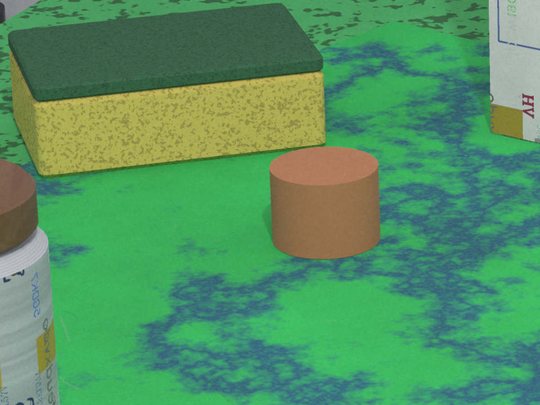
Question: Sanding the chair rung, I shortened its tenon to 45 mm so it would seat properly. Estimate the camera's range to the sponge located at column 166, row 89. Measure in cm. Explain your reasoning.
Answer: Real size ≈ 12.5 cm
Endpoints: (13, 106), (323, 73)
Apparent size = √((323 − 13)² + (106 − 73)²) = 312 px
Focal length ≈ 3220 px
Distance from the camera = focal length × real size / apparent size = 3220 × 12.5 / 312 = 129.0 cm
